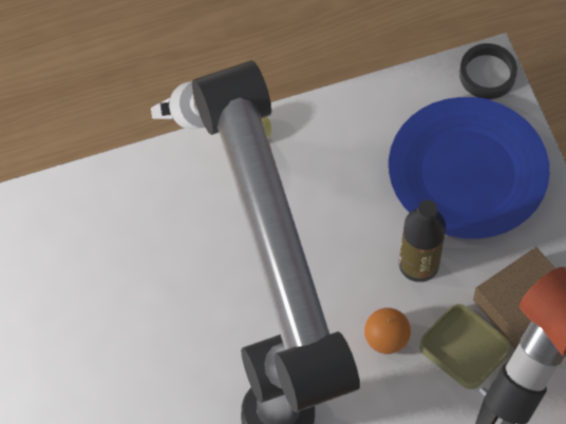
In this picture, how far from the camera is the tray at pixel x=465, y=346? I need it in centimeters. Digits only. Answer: 437
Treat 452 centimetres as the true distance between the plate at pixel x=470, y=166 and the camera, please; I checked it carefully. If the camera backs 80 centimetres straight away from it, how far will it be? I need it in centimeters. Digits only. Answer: 532
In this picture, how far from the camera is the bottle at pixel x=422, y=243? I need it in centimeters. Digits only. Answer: 430
